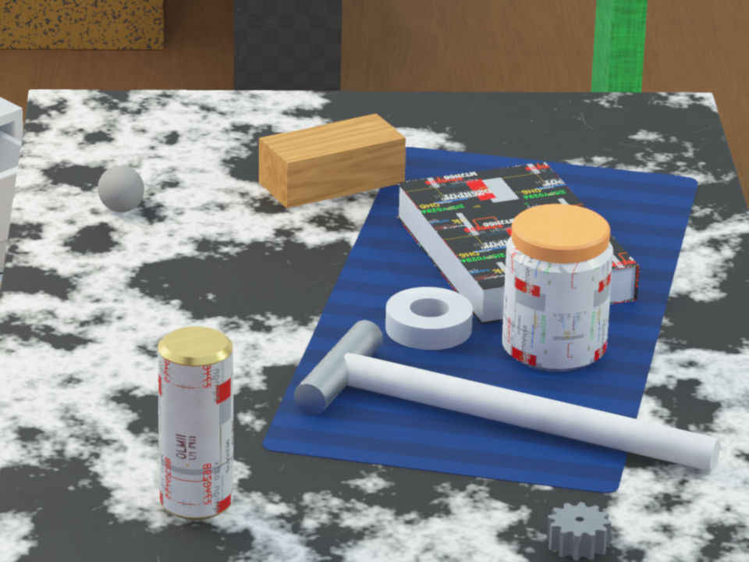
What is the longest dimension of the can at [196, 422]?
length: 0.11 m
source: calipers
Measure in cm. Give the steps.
Physical size = 11.0 cm (your figure)
No estimate is needed, so the answer is 11.0 cm.
